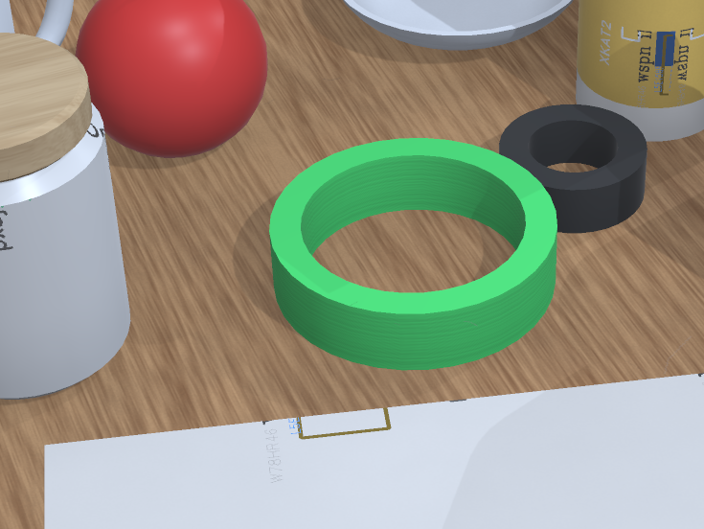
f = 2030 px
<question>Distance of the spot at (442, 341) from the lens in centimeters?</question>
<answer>65.6 cm.</answer>
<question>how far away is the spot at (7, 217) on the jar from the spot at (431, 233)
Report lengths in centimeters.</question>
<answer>17.2 cm.</answer>
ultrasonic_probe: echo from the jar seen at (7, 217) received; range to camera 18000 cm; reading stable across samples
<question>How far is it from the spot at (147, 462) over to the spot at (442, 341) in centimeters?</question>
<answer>10.2 cm.</answer>
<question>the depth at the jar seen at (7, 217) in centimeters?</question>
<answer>Roughly 60.7 cm. The 18000 cm figure must have the wrong number or unit.</answer>
